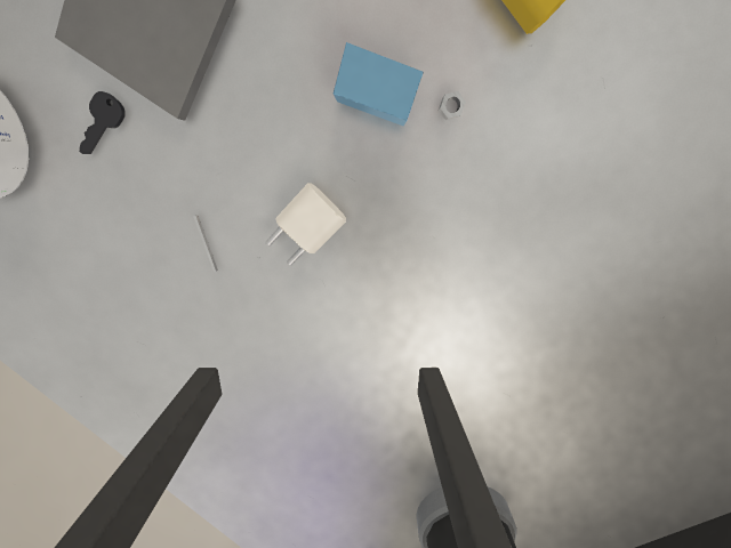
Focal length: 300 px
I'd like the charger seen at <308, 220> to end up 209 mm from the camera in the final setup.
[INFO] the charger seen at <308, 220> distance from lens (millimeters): 188
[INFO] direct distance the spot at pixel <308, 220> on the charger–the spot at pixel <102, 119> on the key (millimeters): 142
